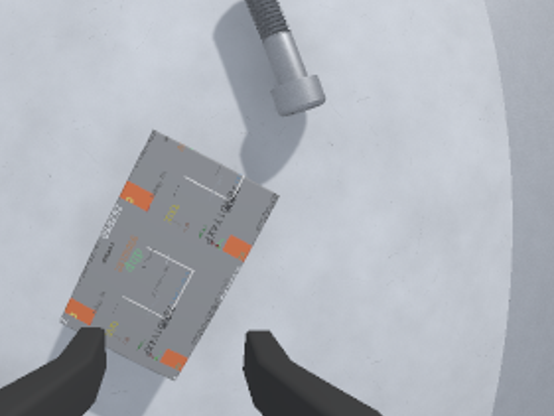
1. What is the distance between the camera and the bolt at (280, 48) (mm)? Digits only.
238
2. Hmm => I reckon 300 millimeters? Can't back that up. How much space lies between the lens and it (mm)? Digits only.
238
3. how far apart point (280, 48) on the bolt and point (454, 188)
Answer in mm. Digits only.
159
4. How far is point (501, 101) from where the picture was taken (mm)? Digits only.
297
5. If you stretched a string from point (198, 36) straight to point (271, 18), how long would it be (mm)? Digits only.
50
